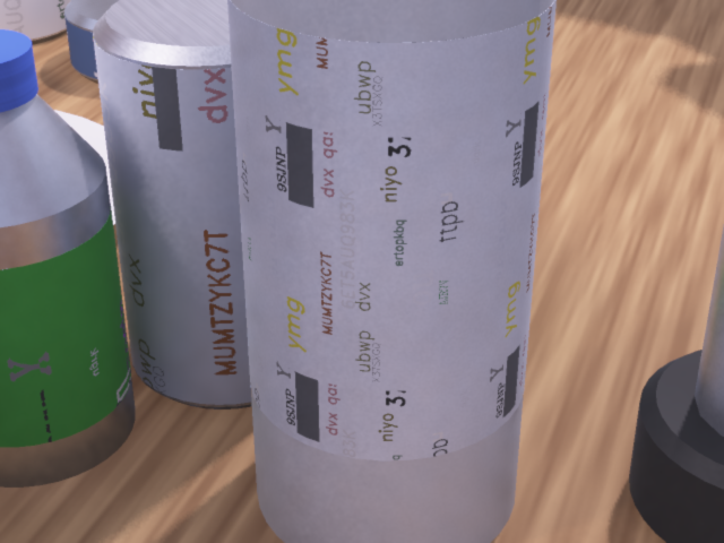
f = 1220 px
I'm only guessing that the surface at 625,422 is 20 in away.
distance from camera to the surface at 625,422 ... 15.1 in
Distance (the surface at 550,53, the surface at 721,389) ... 4.1 in
